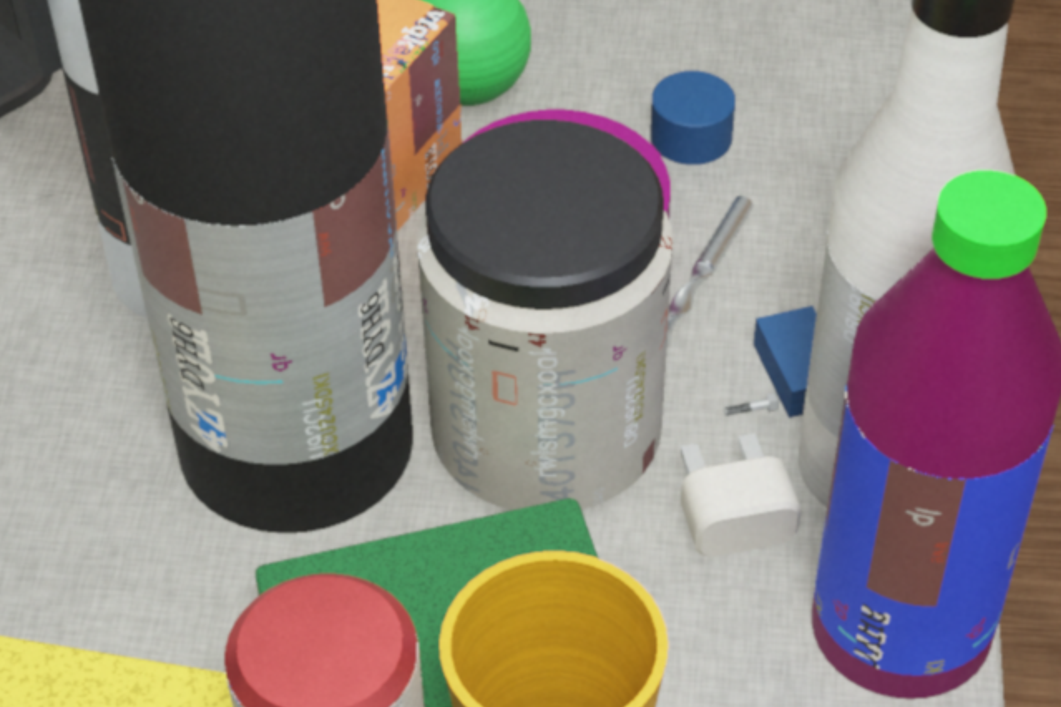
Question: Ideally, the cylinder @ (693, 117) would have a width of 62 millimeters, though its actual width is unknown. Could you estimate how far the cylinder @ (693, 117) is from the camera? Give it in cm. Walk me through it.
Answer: Real span: about 3.4 cm
Edges: (652, 116), (733, 119)
Span in the image = sqrt((733 - 652)^2 + (119 - 116)^2) = 81 px
Focal length: about 2150 px
Depth = focal length * real span / span in the image = 2150 * 3.4 / 81 = 90.2 cm
